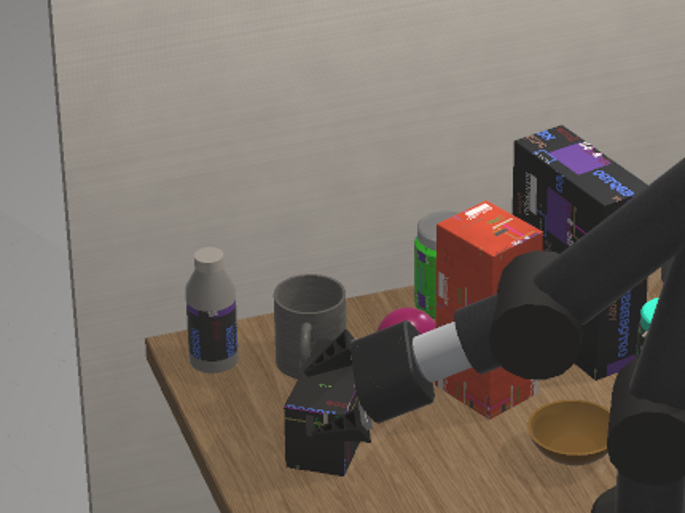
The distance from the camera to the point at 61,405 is 4.23 meters.
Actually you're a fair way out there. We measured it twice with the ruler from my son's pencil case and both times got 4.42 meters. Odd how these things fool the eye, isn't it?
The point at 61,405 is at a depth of 4.42 meters.
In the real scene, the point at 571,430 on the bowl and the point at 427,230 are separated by 0.29 meters, point to point.
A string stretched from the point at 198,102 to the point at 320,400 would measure 0.61 meters.
